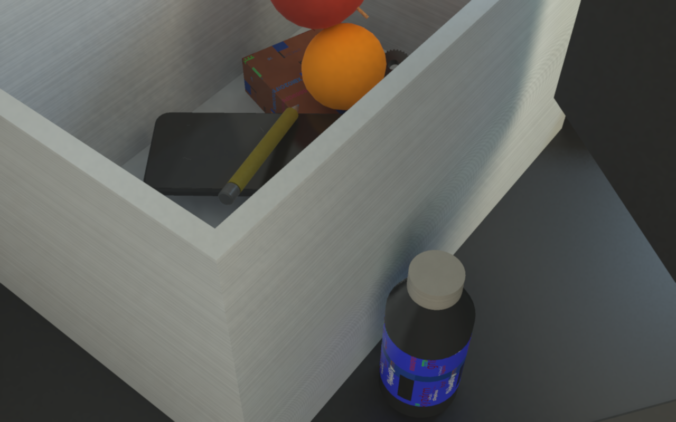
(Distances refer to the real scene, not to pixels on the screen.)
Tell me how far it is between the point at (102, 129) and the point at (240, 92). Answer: I get 13.7 cm.
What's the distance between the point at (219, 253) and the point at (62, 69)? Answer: Estimated: 28.7 cm.
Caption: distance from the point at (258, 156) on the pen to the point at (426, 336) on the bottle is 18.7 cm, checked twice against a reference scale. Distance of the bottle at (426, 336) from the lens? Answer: The camera is 44.6 cm from the bottle at (426, 336).
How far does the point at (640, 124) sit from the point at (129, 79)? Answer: It comes to 35.9 cm.
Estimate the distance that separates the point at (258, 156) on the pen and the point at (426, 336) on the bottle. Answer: It comes to 18.7 cm.
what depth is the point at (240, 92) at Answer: That's 70 cm.
